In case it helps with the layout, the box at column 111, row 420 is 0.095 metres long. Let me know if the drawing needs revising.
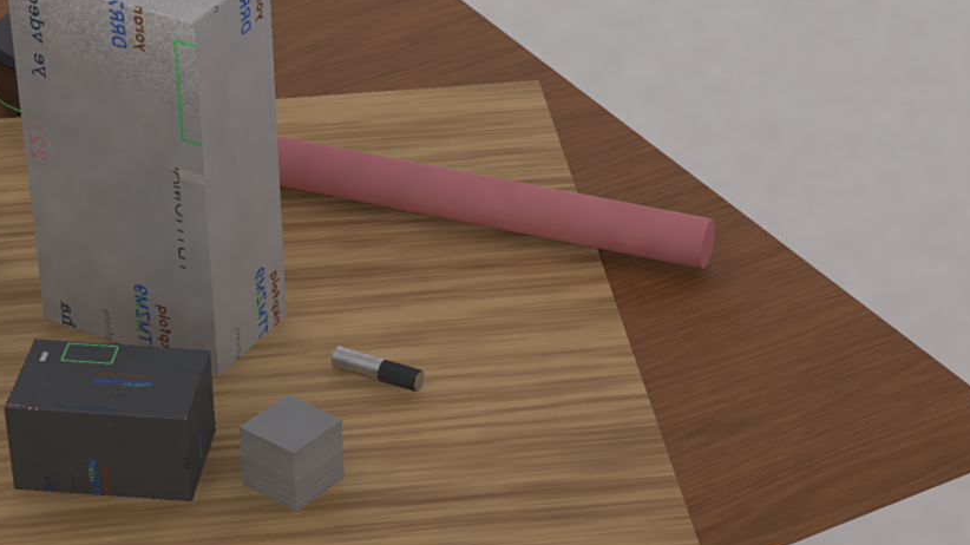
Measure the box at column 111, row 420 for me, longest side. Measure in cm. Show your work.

Actual size = 9.5 cm, as given
There's nothing to calculate: the length is 9.5 cm.
